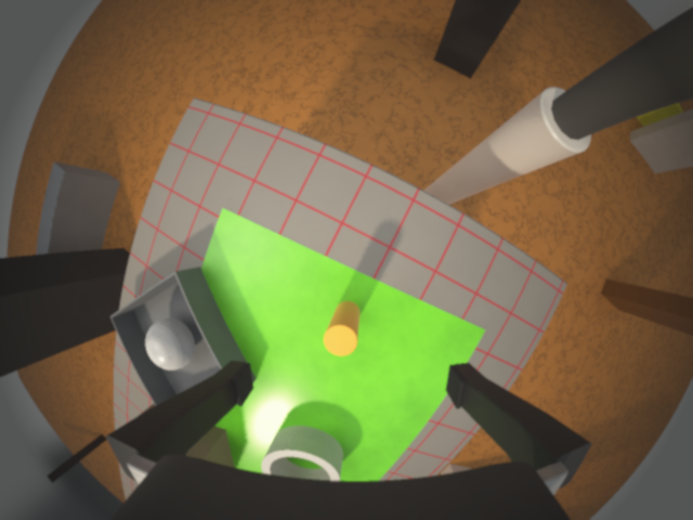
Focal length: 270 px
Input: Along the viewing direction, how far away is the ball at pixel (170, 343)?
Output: 23.8 centimetres
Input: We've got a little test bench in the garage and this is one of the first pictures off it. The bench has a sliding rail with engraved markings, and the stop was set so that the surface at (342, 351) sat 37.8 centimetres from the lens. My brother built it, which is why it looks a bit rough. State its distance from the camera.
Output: 37.8 centimetres
